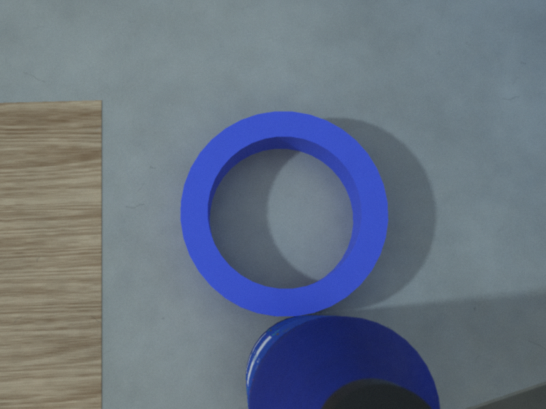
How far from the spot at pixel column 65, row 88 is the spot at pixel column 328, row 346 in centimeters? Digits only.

22.4

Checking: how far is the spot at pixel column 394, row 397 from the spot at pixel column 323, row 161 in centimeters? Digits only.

20

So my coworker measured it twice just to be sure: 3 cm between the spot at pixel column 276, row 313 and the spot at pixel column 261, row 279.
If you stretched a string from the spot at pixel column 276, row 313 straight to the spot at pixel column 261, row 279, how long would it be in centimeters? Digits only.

3

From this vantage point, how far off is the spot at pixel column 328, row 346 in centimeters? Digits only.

18.5

